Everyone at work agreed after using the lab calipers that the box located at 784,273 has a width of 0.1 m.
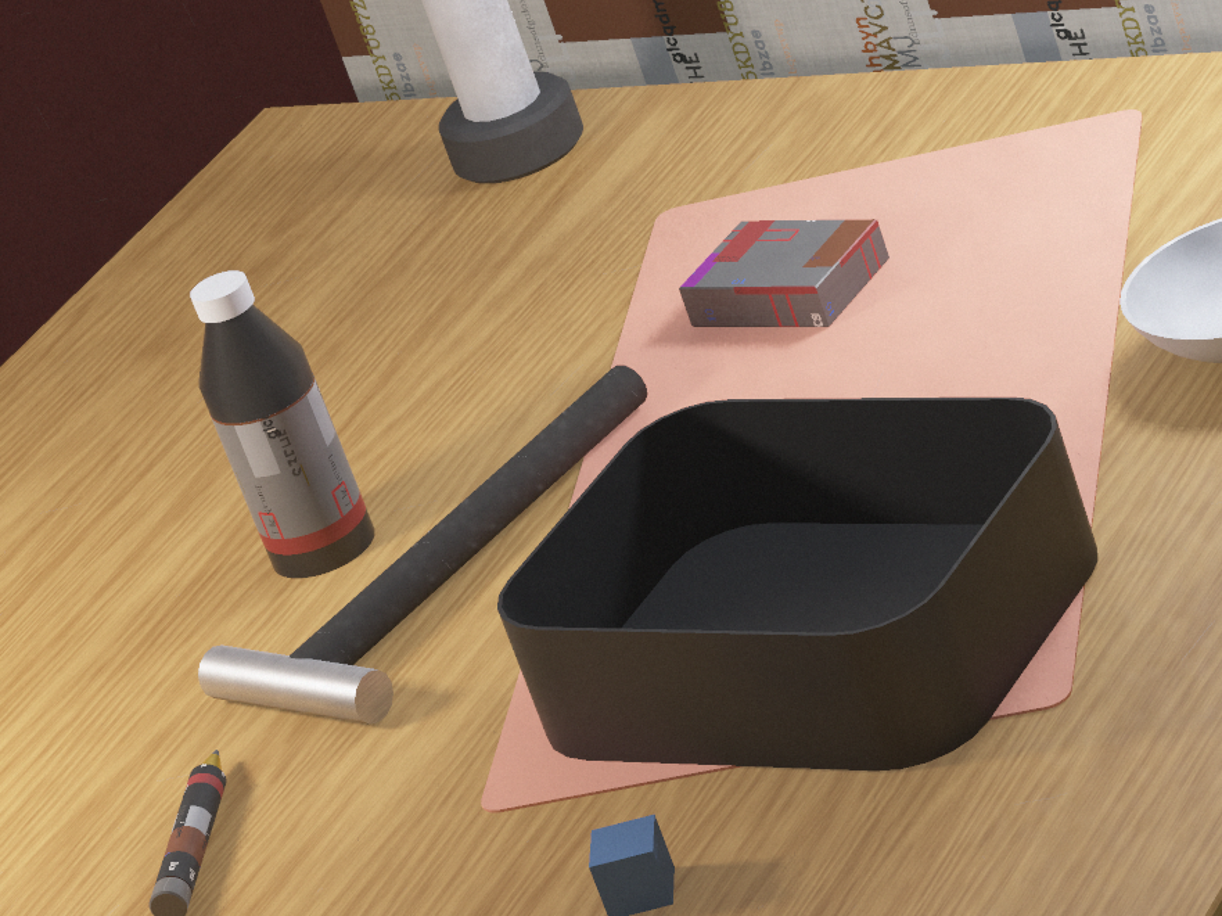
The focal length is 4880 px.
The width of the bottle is 0.06 m.
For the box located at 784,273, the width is 0.1 m.
